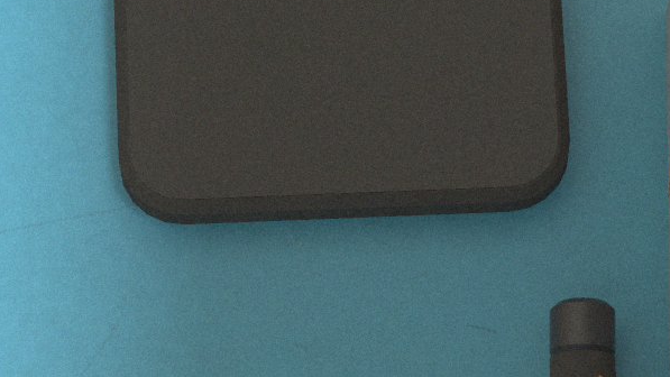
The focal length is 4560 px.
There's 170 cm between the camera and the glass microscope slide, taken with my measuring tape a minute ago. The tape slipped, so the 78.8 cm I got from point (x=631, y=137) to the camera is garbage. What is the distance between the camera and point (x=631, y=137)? 73.1 cm
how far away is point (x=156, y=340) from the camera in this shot 72 cm
